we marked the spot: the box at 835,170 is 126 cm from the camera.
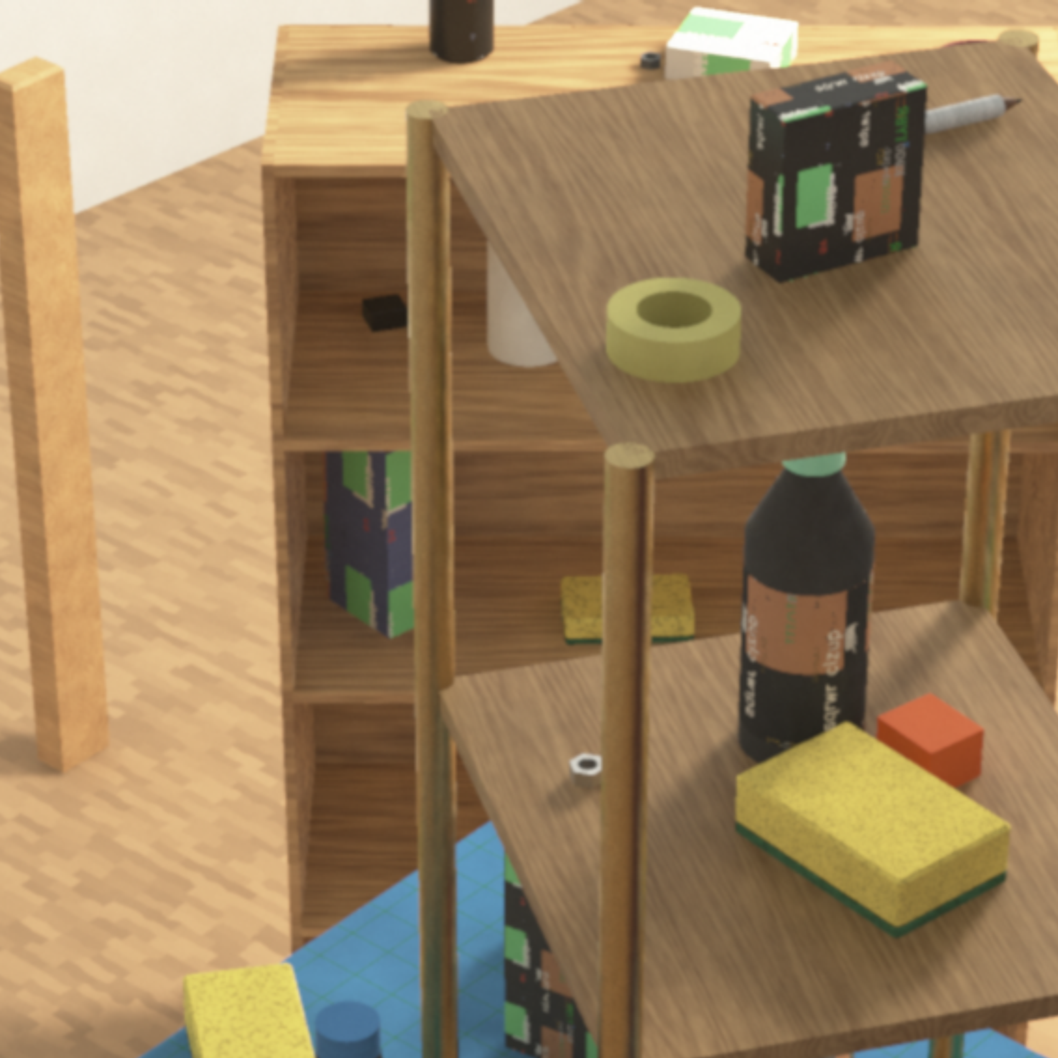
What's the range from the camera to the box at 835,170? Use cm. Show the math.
Depth ≈ 126.0 cm (your figure)
So the depth is 126.0 cm.
